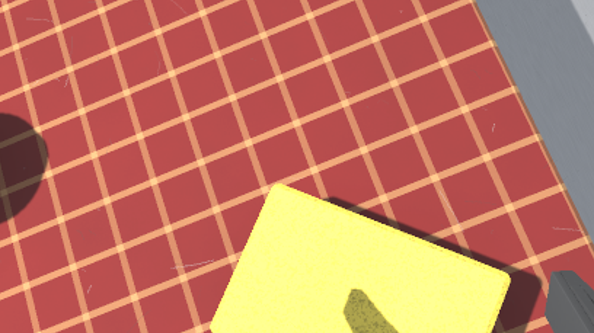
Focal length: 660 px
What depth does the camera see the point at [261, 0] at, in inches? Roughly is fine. Relative to the camera, the point at [261, 0] sits at a depth of 13 in.
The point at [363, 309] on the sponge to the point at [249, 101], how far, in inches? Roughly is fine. Going straight from the point at [363, 309] on the sponge to the point at [249, 101] covers 5 in.
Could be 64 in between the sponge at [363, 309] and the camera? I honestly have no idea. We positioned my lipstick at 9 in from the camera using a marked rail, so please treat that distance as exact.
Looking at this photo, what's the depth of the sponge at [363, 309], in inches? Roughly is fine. Measured from the camera, the sponge at [363, 309] is 9 in away.
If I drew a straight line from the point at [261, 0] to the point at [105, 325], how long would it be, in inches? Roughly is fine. The Euclidean distance from the point at [261, 0] to the point at [105, 325] measures 7 in.
